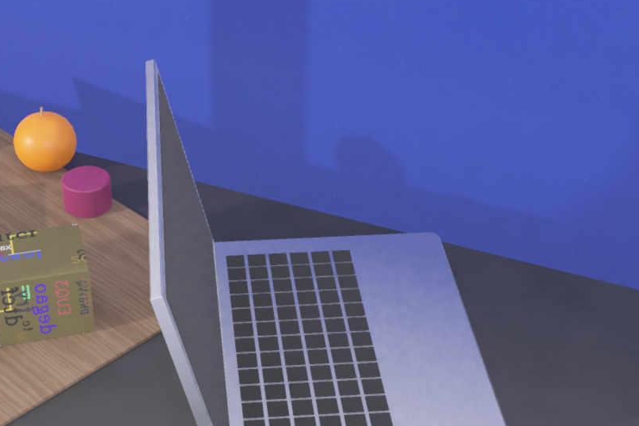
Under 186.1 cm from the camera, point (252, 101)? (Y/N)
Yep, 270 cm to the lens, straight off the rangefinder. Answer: N
